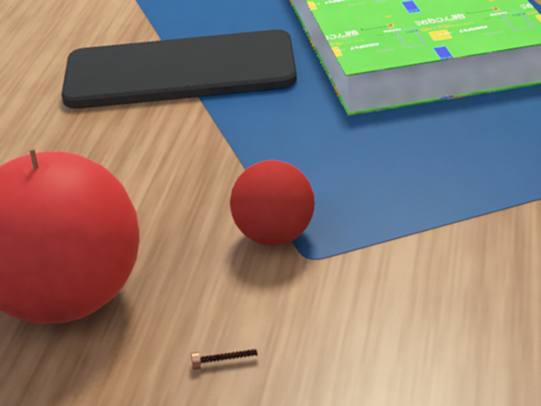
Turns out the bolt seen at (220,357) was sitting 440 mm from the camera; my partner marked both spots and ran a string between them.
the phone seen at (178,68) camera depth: 621 mm
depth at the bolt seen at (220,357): 440 mm
